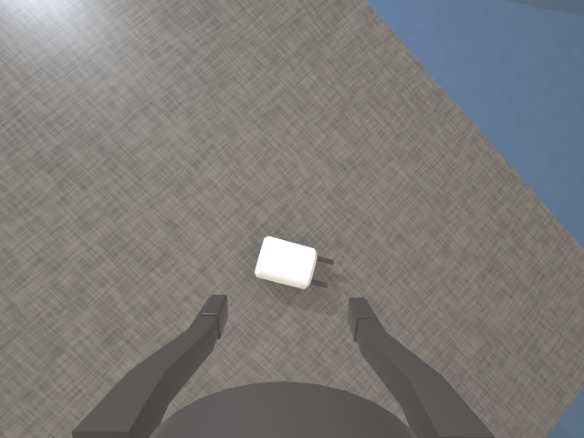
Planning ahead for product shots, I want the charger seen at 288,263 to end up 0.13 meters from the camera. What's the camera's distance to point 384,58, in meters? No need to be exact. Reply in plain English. Point 384,58 is at a depth of 0.24 meters.
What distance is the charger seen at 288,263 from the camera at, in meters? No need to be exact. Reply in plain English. The charger seen at 288,263 has a depth from the camera of 0.2 meters.
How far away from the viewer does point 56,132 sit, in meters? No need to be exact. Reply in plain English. Seen from the camera, point 56,132 lies at a depth of 0.2 meters.
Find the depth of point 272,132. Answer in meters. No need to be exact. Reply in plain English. In camera coordinates, point 272,132 has a depth of 0.23 meters.
